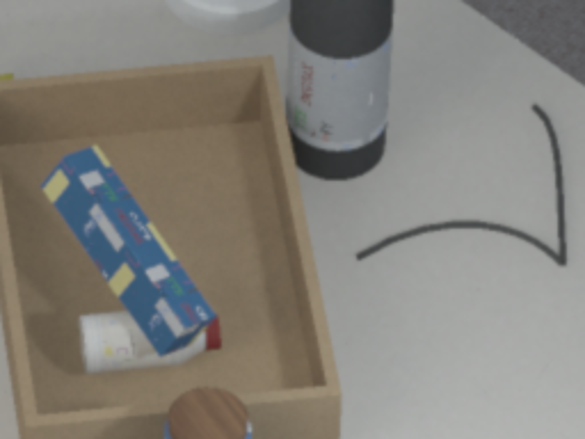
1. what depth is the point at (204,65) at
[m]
4.75 m.
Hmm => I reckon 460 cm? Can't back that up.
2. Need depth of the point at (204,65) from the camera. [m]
4.75 m.
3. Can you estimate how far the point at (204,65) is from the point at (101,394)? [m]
0.33 m.
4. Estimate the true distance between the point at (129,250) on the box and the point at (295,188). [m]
0.18 m.
